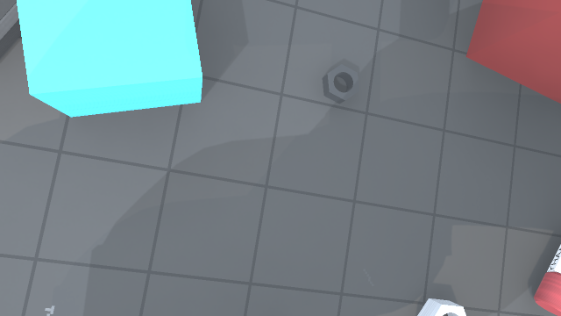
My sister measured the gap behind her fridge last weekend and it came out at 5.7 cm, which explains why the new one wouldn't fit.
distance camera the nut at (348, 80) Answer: 11.7 cm
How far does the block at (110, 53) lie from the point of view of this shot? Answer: 8 cm
